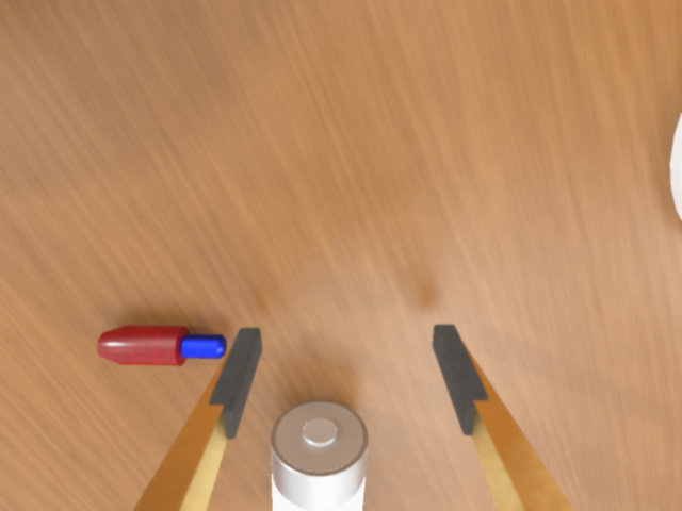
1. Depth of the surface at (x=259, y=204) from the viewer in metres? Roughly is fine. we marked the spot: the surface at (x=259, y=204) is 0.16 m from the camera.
0.16 m
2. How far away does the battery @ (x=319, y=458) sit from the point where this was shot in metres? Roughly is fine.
0.16 m
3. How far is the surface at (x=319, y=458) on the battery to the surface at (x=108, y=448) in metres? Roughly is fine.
0.12 m
